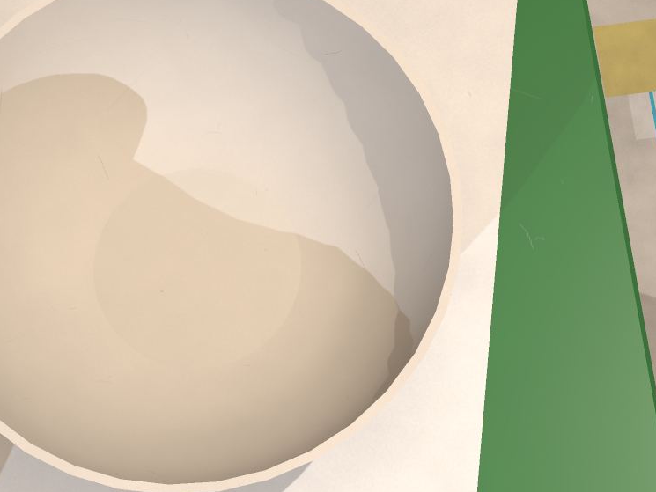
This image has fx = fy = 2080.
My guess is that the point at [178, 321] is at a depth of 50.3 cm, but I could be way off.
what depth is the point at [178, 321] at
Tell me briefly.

Maybe 69.3 cm.

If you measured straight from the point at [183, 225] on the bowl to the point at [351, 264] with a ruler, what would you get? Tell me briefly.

Just about 5.9 cm.

